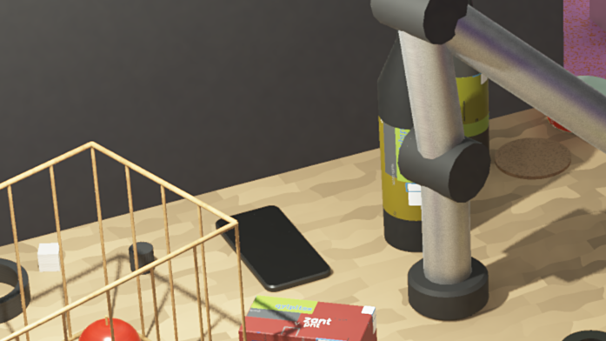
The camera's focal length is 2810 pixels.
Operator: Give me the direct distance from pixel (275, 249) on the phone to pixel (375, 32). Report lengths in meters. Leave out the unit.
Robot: 0.5
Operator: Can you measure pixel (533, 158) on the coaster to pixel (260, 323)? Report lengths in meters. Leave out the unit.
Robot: 0.5
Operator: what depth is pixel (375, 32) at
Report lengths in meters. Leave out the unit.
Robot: 3.3
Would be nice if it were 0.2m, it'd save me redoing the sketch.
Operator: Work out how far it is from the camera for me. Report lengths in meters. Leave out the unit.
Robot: 3.3
